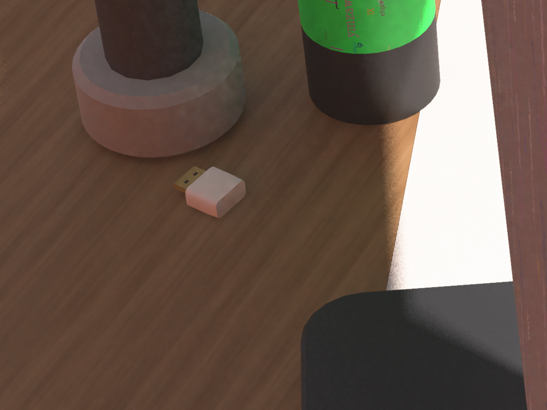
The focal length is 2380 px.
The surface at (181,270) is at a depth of 100 centimetres.
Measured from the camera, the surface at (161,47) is 103 centimetres away.
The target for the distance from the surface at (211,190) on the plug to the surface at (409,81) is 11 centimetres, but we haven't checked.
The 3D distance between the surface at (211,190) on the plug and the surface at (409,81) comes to 10 centimetres.
